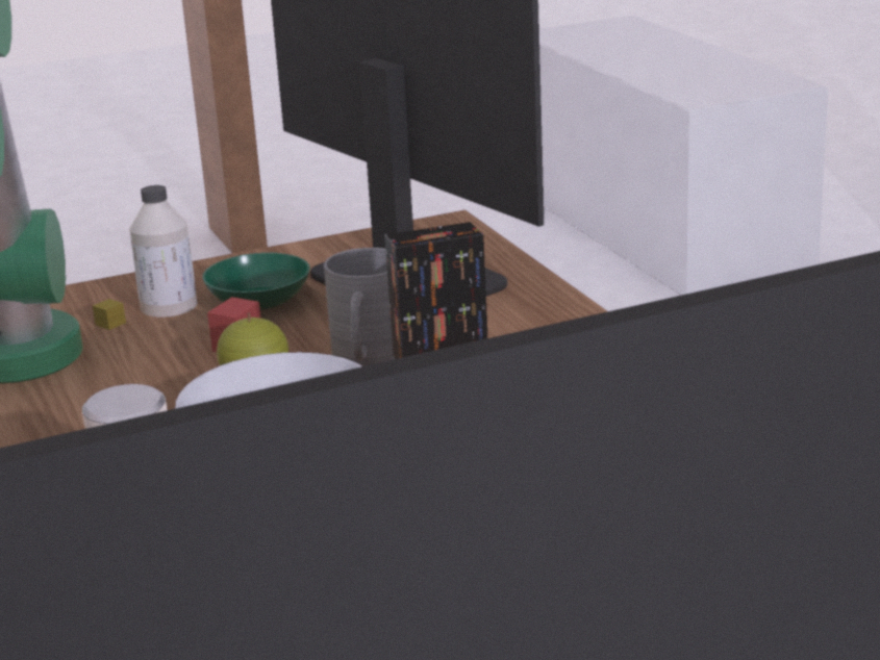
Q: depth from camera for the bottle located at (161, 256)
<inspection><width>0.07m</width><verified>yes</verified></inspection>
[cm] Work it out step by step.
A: Actual span ≈ 7.0 cm (as stated)
Edges: (132, 254), (190, 246)
Apparent span = √((190 - 132)² + (254 - 246)²) = 59 px
Focal length ≈ 1530 px
Depth = focal length × actual span / apparent span = 1530 × 7.0 / 59 = 181.5 cm
